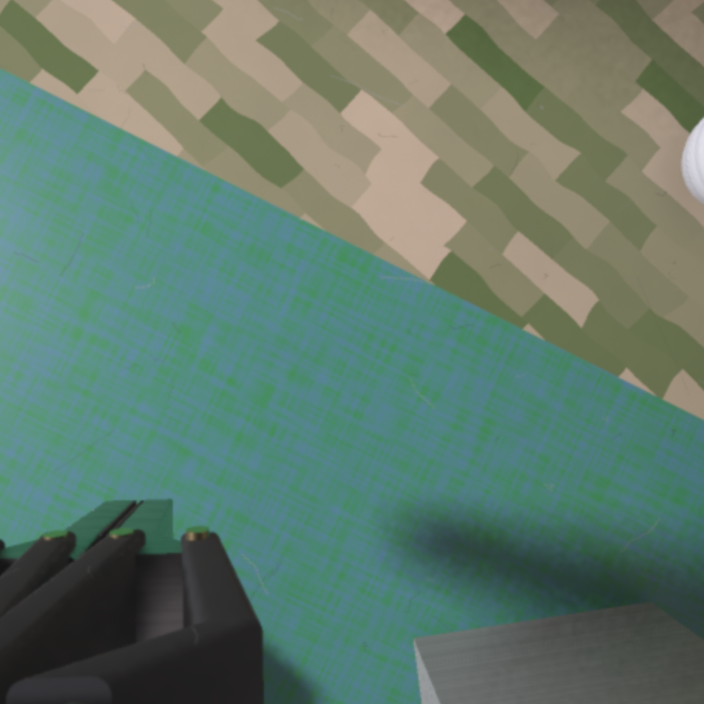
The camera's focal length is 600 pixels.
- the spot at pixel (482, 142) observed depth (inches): 9.2
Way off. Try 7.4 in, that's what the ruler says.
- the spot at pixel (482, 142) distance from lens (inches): 7.4
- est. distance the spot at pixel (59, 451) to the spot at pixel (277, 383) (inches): 2.7
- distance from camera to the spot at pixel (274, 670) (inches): 7.2
